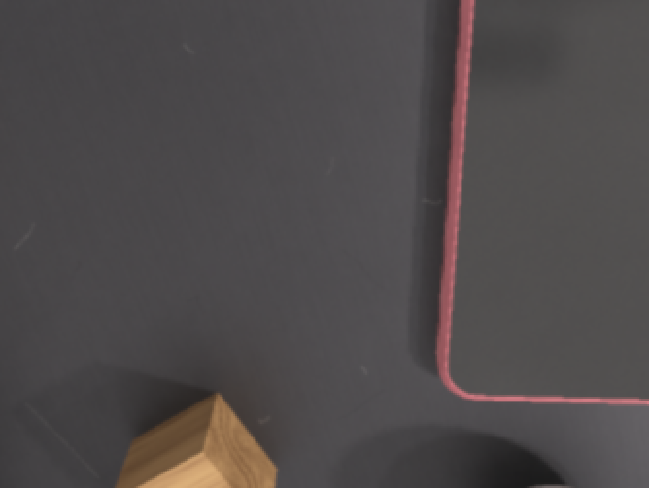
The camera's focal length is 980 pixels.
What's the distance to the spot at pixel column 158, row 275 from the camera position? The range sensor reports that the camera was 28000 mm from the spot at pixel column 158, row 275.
That 28000 mm doesn't fit this picture. I'd estimate 232 mm.
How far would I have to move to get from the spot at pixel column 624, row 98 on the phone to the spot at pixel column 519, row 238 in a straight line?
approx. 37 mm
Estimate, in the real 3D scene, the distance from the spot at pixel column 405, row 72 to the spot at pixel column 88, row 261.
approx. 86 mm
